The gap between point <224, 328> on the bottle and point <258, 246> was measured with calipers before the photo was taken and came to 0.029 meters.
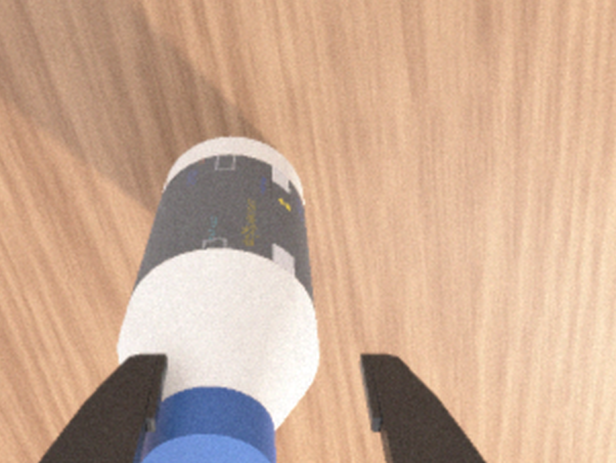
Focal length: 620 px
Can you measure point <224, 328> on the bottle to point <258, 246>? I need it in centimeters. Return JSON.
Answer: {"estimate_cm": 2.9}
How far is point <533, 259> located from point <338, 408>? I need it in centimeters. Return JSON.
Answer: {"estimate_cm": 11.5}
